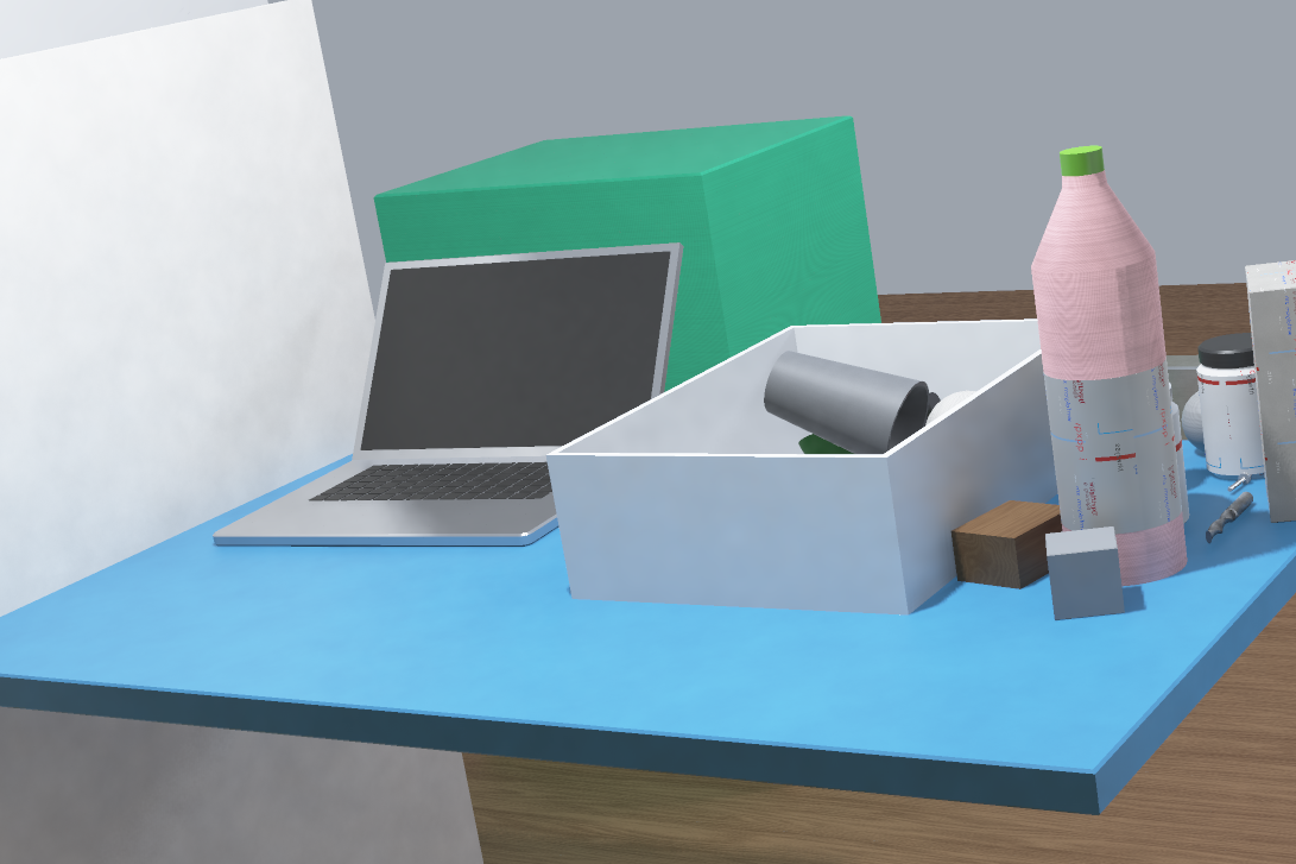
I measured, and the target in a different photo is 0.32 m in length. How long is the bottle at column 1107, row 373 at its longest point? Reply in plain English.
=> 0.32 m or so.
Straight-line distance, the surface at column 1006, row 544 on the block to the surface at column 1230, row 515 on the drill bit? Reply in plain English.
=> I get 0.19 m.
